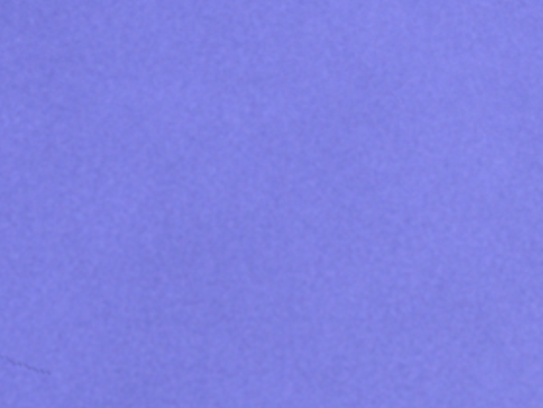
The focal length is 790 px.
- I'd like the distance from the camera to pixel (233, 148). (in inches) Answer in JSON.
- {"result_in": 6.9}
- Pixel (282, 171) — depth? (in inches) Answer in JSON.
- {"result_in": 6.9}
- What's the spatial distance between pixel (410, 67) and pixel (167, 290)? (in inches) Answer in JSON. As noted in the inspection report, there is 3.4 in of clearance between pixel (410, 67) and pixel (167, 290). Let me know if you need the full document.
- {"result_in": 3.4}
